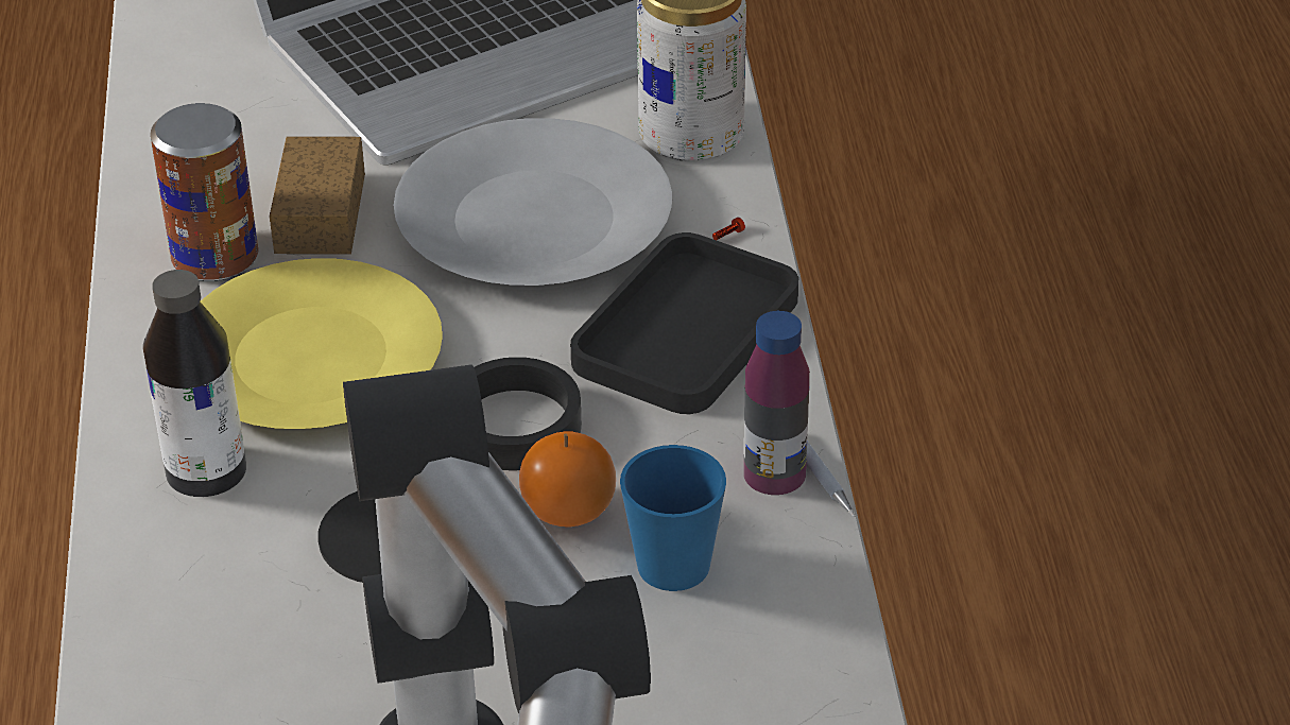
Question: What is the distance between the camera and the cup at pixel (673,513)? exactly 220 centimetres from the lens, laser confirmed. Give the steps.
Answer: Depth = 220.0 cm (as stated)
So the depth is 220.0 cm.
